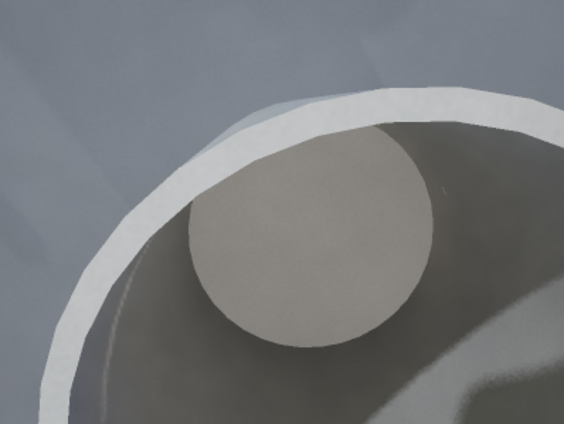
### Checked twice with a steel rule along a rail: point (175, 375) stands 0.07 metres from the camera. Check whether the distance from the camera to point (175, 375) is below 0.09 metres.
yes

